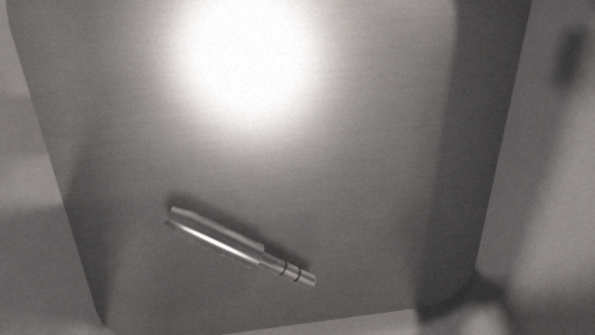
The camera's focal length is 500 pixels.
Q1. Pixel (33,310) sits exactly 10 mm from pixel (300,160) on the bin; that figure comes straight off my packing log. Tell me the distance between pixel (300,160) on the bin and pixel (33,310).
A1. It looks closer to 10.3cm, so I'd double-check that 10 mm.

